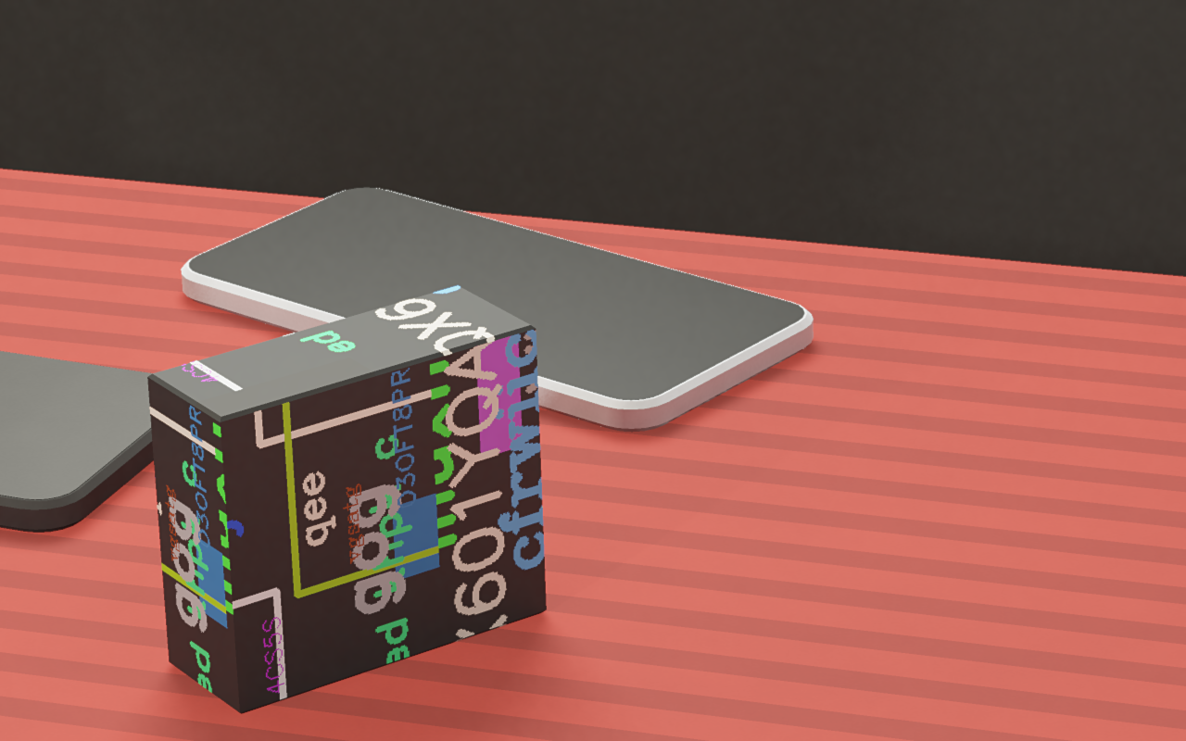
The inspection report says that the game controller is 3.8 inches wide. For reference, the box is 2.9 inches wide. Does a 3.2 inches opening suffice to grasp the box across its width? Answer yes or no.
Yes
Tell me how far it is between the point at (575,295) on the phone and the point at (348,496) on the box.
6.8 inches
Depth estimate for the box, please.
32.5 inches
